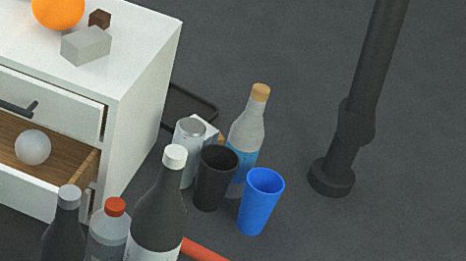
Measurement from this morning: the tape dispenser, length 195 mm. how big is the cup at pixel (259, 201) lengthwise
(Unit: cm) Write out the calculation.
Distance ≈ 118.7 cm
Edges: (240, 231), (270, 170)
Span in pixels = √((270 − 240)² + (231 − 170)²) = 68 px
Focal length ≈ 690 px
Physical span = distance × span in pixels / focal length = 118.7 × 68 / 690 = 11.7 cm
